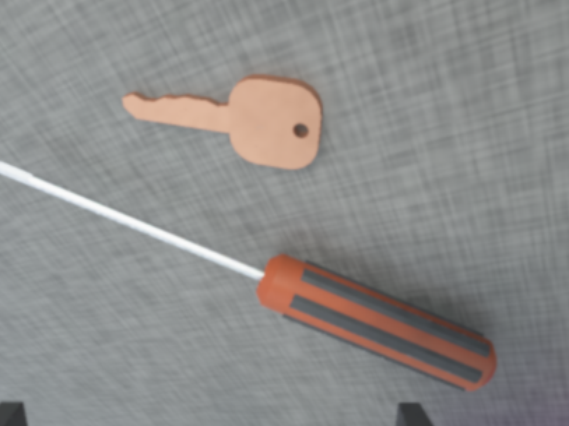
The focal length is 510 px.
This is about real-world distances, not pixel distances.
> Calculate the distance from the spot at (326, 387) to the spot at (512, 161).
4.5 inches.
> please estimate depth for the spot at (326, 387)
7.6 inches.
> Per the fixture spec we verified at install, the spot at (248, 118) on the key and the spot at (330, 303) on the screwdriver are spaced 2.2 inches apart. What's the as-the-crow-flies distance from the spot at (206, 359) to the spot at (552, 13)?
6.4 inches.
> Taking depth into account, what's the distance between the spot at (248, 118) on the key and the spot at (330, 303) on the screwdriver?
2.2 inches.
